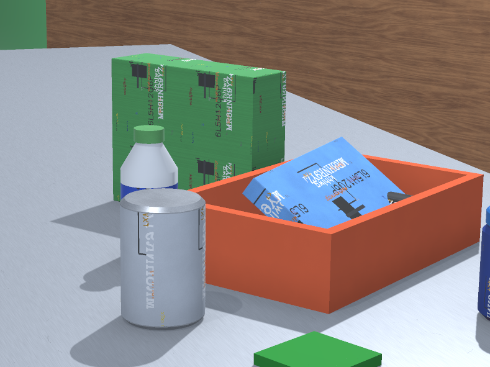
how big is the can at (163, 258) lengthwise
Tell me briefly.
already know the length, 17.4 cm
It's 17.4 cm long.
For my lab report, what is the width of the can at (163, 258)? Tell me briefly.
10.1 cm
